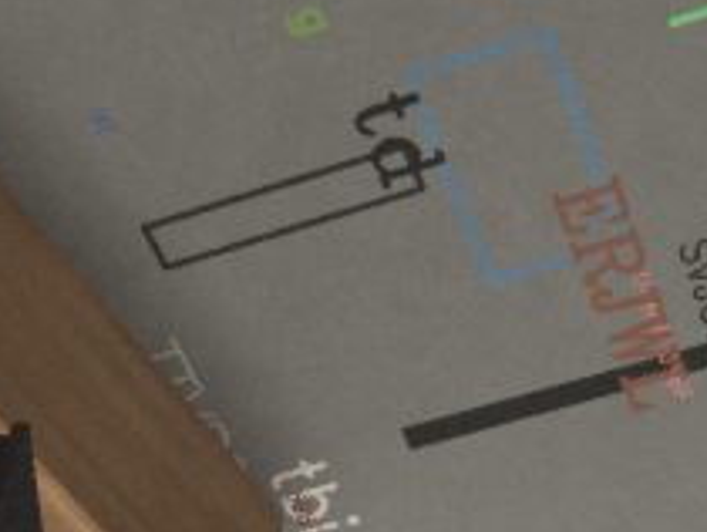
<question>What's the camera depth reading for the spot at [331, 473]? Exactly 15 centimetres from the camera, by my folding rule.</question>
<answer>15 centimetres</answer>
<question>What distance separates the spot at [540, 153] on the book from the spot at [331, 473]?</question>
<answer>3.9 centimetres</answer>
